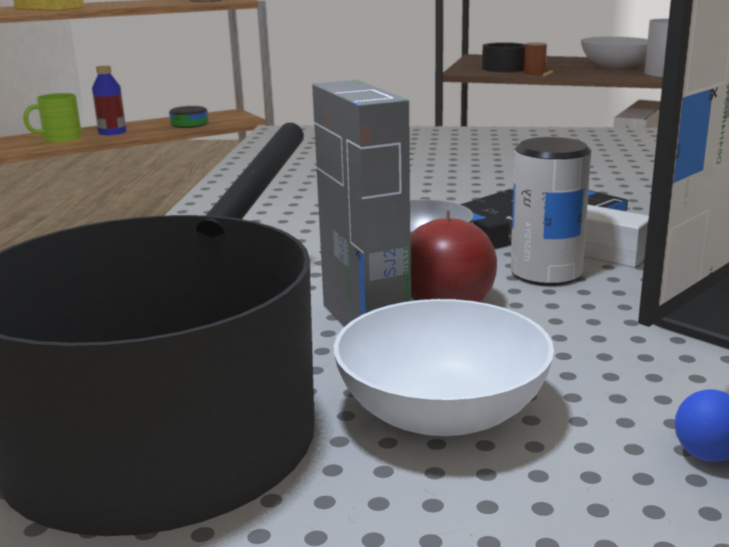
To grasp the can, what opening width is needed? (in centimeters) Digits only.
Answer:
6.4
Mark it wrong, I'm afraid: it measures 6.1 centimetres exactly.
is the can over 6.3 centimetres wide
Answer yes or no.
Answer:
No.
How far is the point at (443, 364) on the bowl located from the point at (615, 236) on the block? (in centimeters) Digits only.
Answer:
26.5
